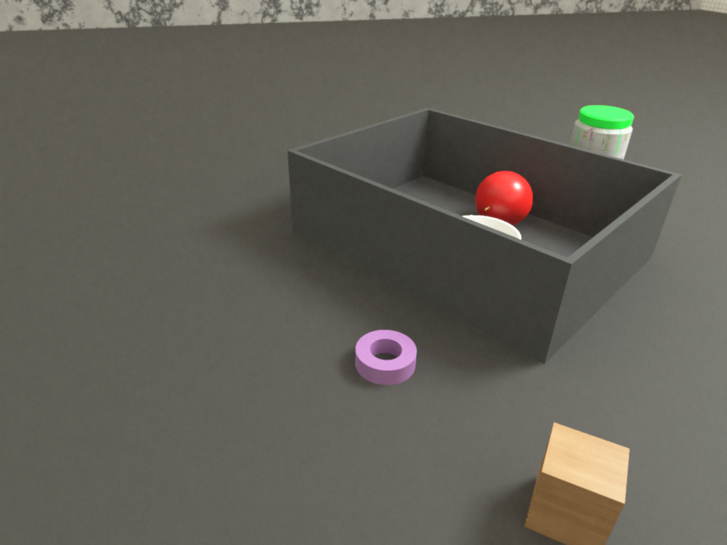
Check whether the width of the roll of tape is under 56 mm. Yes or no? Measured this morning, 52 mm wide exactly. Yes.
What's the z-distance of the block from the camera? Approximately 311 mm.
